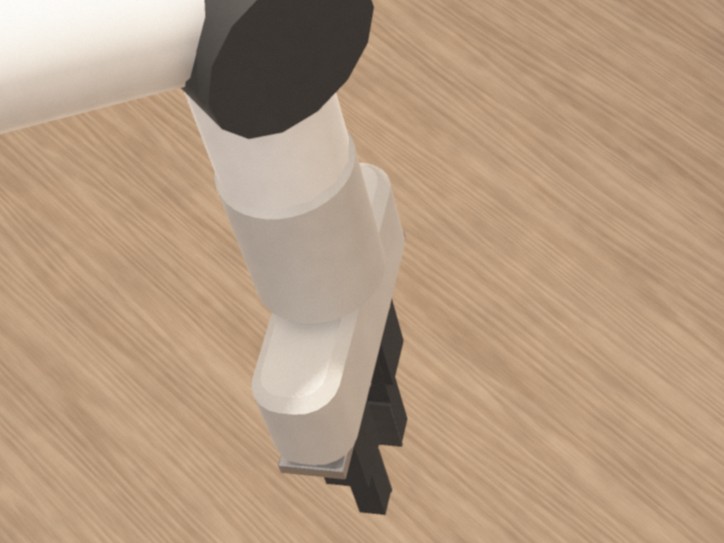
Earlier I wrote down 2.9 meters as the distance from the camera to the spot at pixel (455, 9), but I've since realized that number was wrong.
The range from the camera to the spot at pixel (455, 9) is 2.276 meters.
